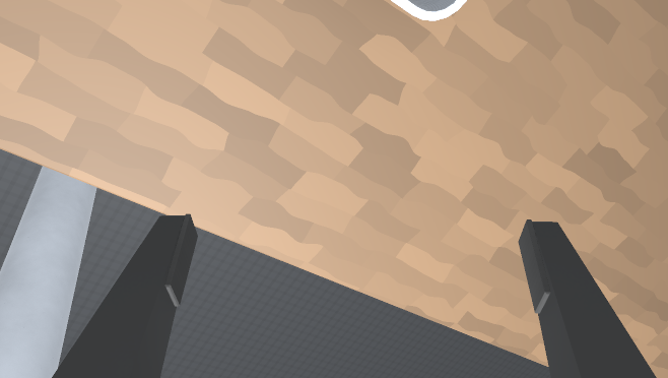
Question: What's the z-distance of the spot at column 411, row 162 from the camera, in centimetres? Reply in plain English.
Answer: Depth: 37.4 cm.

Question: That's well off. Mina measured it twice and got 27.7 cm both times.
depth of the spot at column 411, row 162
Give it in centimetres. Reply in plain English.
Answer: 27.7 cm, as you mentioned.

